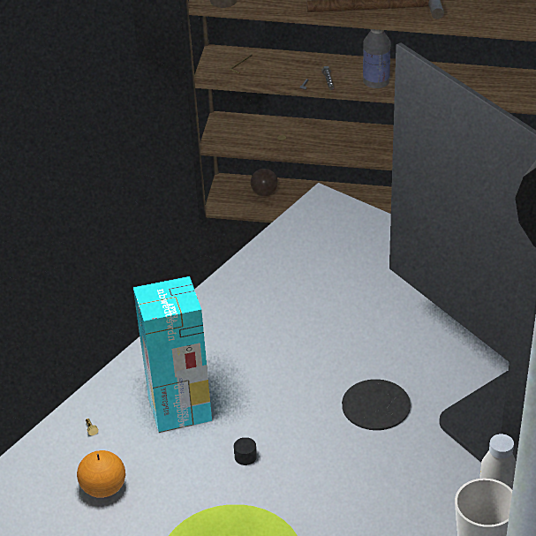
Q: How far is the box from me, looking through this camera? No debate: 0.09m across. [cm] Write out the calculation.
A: Real size ≈ 9.0 cm (from the question)
Opposite edges: (143, 358), (205, 350)
Size in the image = √((205 − 143)² + (358 − 350)²) = 63 px
Focal length ≈ 1430 px
Depth = focal length × real size / size in the image = 1430 × 9.0 / 63 = 204.3 cm
